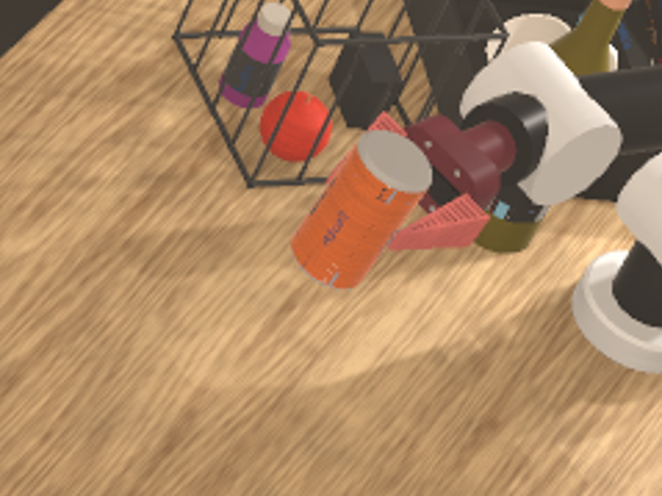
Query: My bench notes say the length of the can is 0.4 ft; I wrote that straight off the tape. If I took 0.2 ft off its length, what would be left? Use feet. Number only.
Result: 0.2
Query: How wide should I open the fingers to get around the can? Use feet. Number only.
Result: 0.2
